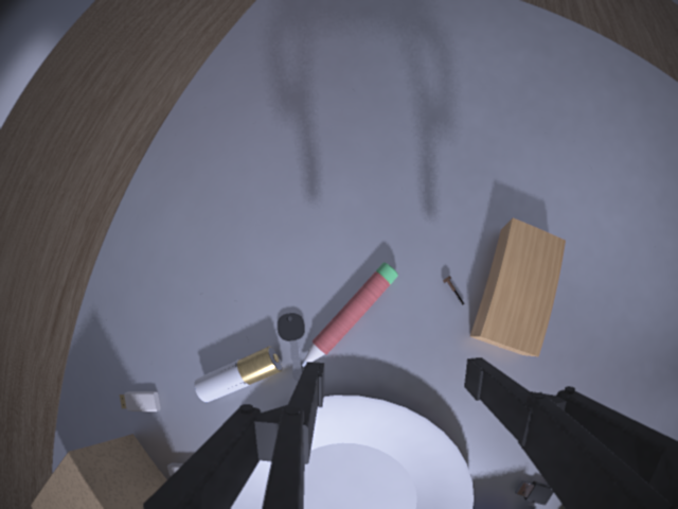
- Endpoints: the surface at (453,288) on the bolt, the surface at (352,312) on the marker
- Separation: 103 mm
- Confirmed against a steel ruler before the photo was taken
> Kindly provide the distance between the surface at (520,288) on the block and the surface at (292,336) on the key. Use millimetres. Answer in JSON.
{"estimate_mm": 226}
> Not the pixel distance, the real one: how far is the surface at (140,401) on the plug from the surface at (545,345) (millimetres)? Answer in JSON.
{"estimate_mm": 463}
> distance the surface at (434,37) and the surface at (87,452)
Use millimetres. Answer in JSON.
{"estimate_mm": 702}
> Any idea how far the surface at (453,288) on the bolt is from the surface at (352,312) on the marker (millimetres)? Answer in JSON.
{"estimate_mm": 103}
